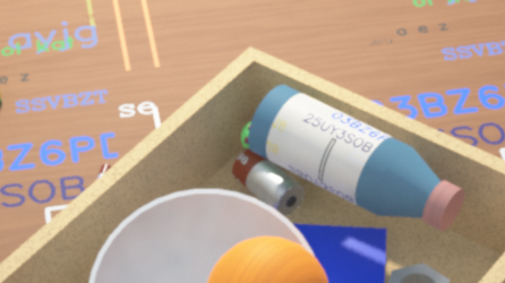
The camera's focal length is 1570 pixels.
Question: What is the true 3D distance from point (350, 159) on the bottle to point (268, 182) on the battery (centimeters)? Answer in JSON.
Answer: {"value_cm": 9.3}

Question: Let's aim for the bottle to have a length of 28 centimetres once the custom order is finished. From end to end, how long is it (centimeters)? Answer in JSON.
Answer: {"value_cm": 14.9}

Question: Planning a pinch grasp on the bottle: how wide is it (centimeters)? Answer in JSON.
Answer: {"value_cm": 4.9}

